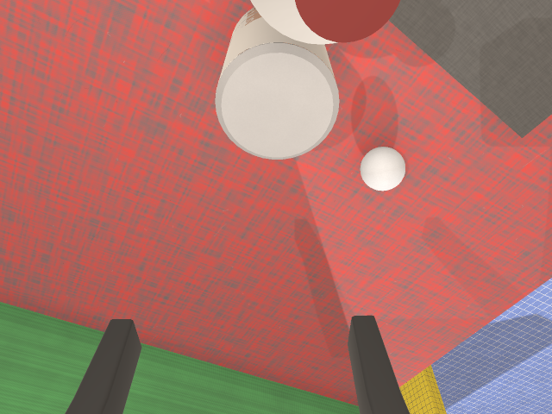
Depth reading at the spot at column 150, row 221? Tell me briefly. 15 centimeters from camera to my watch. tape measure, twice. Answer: Approximately 44.2 centimeters.
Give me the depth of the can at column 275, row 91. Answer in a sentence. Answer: Its depth is about 24 centimeters.
